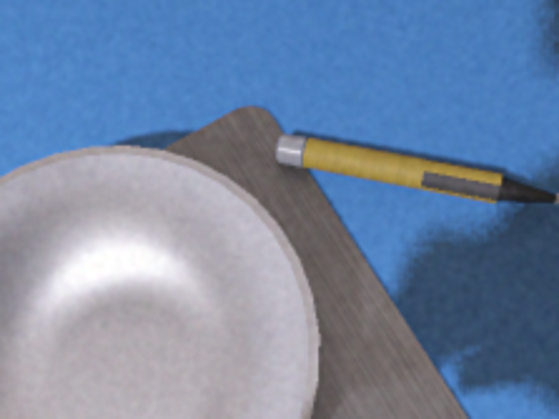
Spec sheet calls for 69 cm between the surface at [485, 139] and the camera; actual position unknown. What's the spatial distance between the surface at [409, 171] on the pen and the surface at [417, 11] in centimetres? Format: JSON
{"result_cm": 8}
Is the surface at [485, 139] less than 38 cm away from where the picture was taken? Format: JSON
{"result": true}
